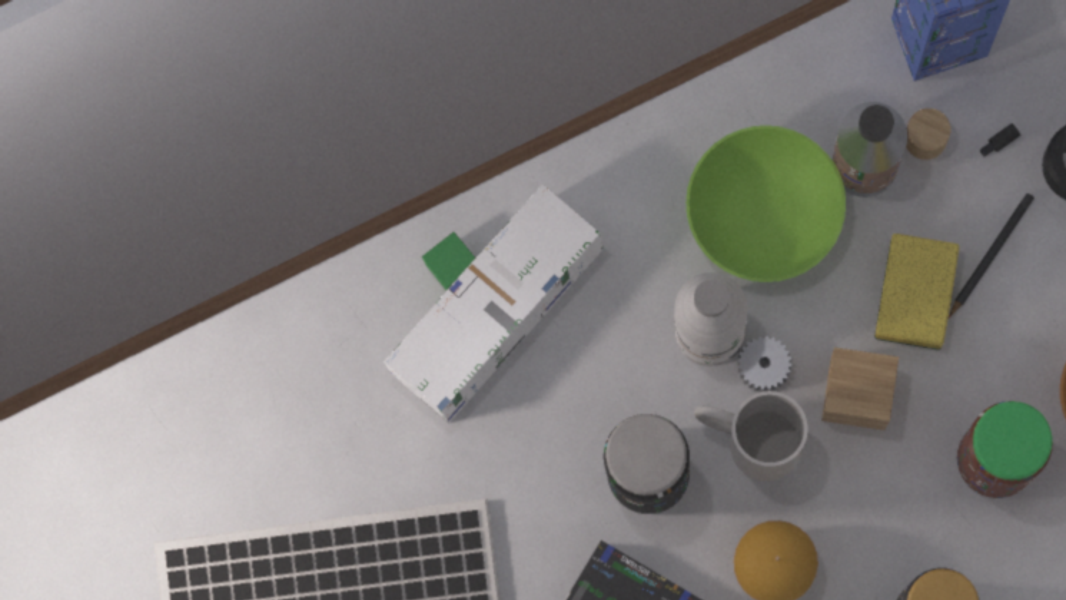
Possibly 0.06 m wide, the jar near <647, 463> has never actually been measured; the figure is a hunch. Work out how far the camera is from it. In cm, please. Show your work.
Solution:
True size ≈ 7.2 cm
Endpoints: (604, 463), (688, 463)
Apparent size = 688 - 604 = 84 px
Focal length ≈ 2550 px
Distance = focal length × true size / apparent size = 2550 × 7.2 / 84 = 218.6 cm
